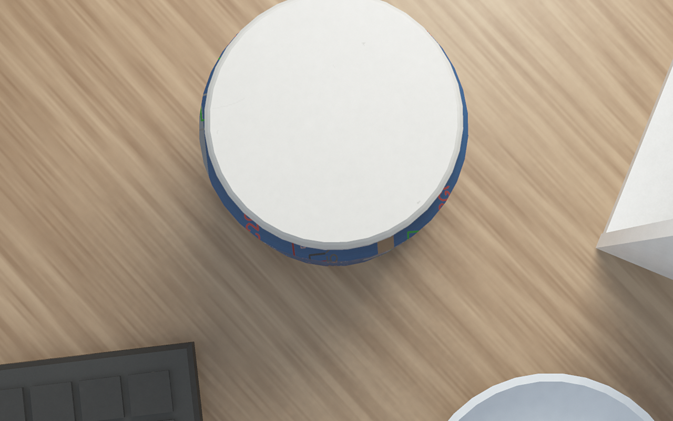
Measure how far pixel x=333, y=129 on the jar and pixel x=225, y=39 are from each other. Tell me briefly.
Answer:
roughly 13.3 cm
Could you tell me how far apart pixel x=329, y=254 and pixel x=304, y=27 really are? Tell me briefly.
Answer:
Roughly 7.4 cm.
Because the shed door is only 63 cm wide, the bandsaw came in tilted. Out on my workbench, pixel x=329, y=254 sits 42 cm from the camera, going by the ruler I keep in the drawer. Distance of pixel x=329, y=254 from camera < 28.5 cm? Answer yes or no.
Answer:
no
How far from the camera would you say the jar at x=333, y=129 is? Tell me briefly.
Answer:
40.4 cm.
